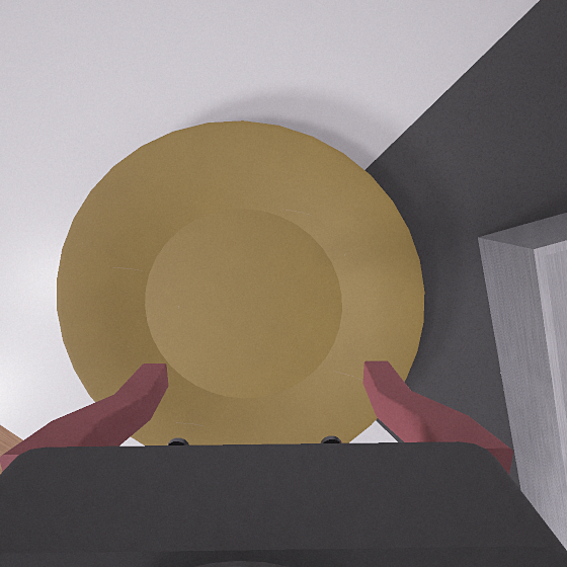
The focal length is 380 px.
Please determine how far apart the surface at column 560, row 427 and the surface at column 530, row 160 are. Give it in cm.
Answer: About 16.1 centimetres
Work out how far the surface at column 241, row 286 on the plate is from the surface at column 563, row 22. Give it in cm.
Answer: About 24.7 centimetres
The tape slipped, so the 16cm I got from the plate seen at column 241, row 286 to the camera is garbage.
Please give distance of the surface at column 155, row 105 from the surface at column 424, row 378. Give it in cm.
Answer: About 25.5 centimetres
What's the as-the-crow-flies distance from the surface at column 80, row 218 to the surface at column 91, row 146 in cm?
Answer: About 4.8 centimetres
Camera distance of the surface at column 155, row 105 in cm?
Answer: About 23.2 centimetres
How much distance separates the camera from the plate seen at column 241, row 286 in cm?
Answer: About 25.2 centimetres
